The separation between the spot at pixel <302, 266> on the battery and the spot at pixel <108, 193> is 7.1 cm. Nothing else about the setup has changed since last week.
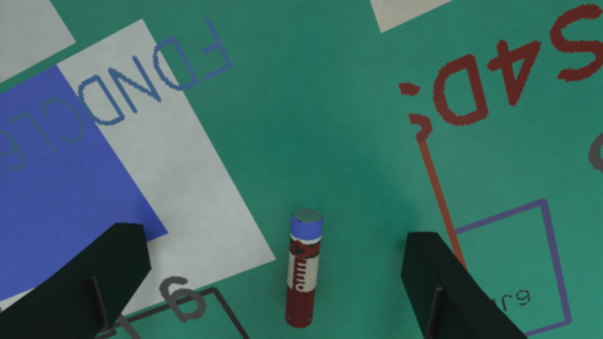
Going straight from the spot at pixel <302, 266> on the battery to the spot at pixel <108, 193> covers 7.1 cm.
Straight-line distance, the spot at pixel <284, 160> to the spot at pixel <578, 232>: 10.6 cm.
